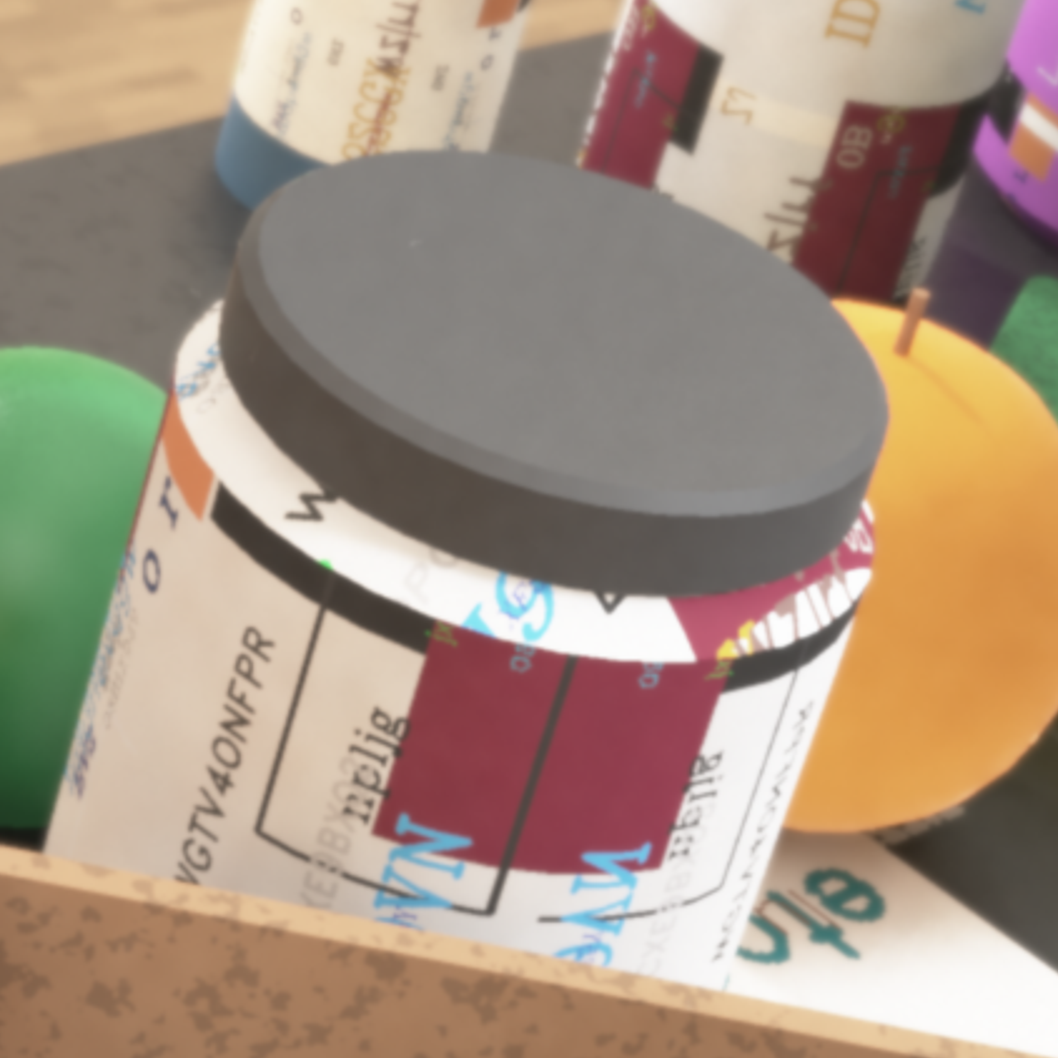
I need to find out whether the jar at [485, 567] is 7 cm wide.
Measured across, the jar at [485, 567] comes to 9 cm.
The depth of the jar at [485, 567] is 65 cm.
